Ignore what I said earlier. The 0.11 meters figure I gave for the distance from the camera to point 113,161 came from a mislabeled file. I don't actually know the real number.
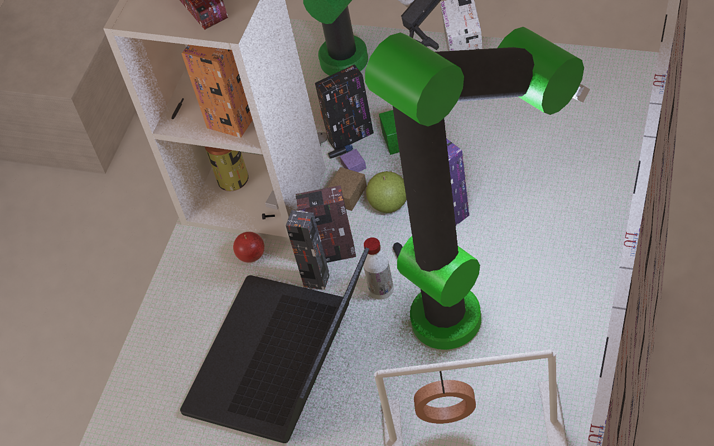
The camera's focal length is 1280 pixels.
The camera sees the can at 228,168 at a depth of 2.57 meters.
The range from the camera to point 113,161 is 3.99 meters.
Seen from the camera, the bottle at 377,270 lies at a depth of 2.36 meters.
